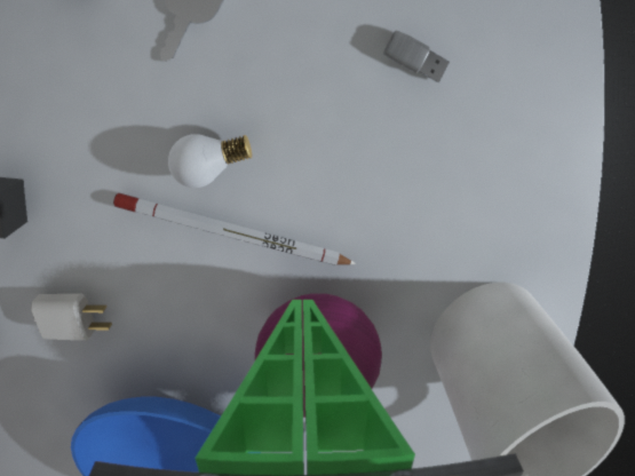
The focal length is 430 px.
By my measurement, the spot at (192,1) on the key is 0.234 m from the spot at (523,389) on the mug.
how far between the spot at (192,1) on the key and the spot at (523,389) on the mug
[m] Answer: 0.234
